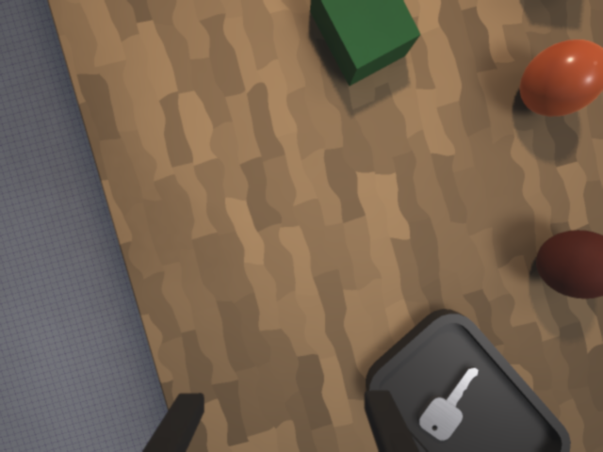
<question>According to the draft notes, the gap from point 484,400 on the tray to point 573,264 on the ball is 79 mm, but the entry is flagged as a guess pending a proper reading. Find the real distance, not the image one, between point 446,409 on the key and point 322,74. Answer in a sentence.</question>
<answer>In the real scene, point 446,409 on the key and point 322,74 are separated by 240 mm, point to point.</answer>
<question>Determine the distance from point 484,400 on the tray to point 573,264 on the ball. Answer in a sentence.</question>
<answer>The Euclidean distance from point 484,400 on the tray to point 573,264 on the ball measures 109 mm.</answer>
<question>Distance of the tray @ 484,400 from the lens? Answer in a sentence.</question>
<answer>The camera sees the tray @ 484,400 at a depth of 220 mm.</answer>
